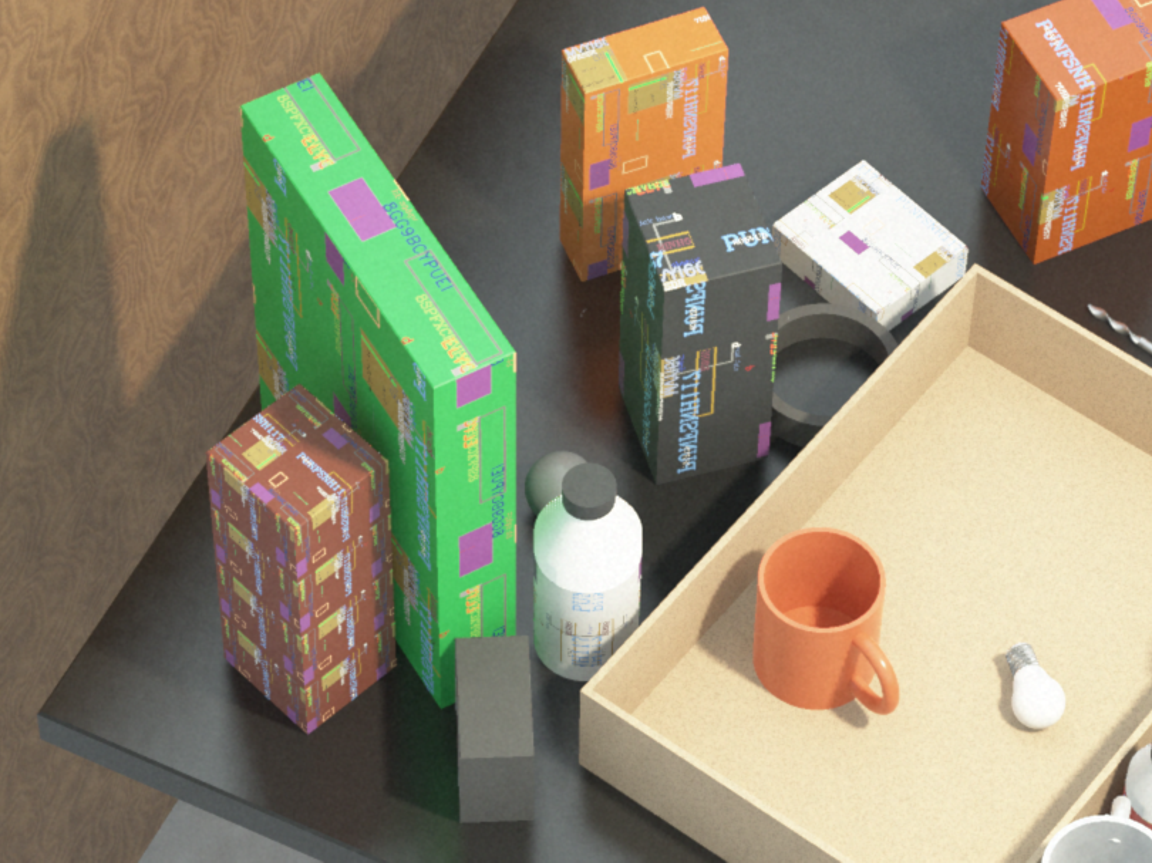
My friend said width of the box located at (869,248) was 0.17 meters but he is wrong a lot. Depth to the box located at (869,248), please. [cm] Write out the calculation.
Physical span: about 9.7 cm
Opposite edges: (809, 199), (929, 300)
Span in the image = sqrt((929 - 809)^2 + (300 - 199)^2) = 157 px
Focal length: about 4680 px
Distance = focal length * physical span / span in the image = 4680 * 9.7 / 157 = 289.1 cm
